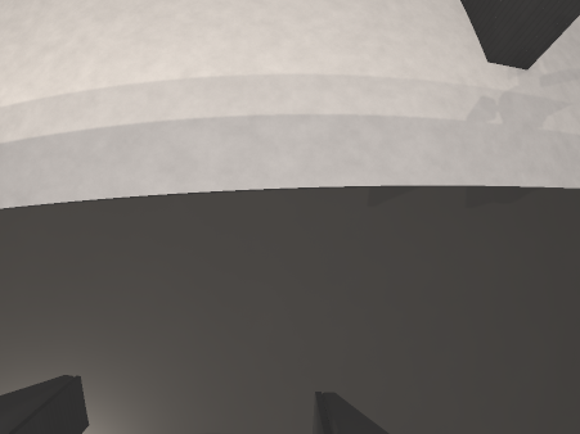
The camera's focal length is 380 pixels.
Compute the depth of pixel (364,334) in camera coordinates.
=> Approximately 25.4 cm
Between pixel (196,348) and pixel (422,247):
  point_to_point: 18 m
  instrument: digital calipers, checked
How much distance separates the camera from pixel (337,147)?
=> Approximately 98.8 cm
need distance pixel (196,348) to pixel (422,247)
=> 18 m can't be right. It looks like about 17.9 cm.
